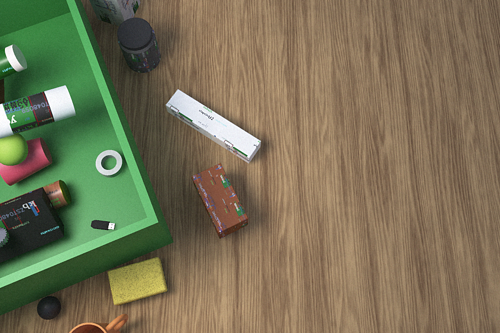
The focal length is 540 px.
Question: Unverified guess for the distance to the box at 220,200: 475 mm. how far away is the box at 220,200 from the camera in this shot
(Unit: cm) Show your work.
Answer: True size ≈ 6.5 cm
Endpoints: (205, 207), (235, 193)
Size in pixels = √((235 − 205)² + (207 − 193)²) = 33 px
Depth = focal length × true size ÷ size in pixels = 540 × 6.5 ÷ 33 = 106.4 cm
